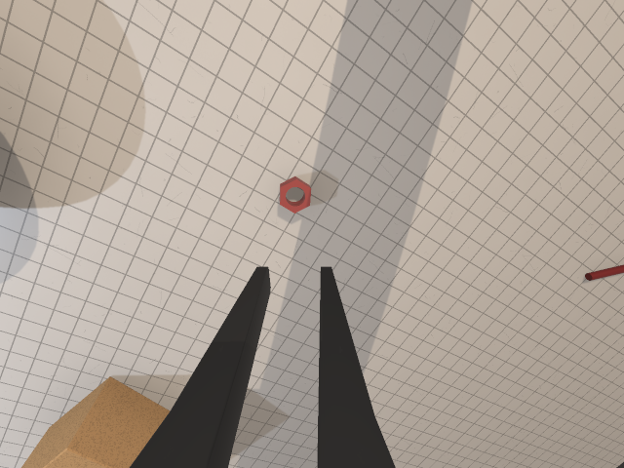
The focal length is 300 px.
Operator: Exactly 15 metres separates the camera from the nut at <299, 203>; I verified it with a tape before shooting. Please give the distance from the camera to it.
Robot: That 15 metres doesn't fit this picture. I'd estimate 0.195 metres.
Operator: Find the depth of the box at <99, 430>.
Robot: 0.203 metres
